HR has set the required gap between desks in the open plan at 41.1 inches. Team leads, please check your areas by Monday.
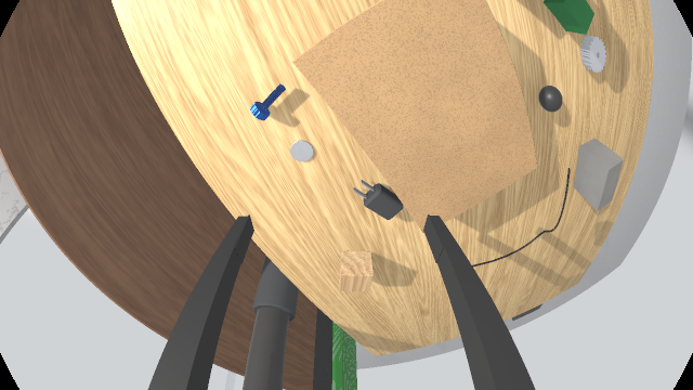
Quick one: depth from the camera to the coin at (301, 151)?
9.4 inches
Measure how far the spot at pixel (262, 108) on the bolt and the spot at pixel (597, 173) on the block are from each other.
17.1 inches
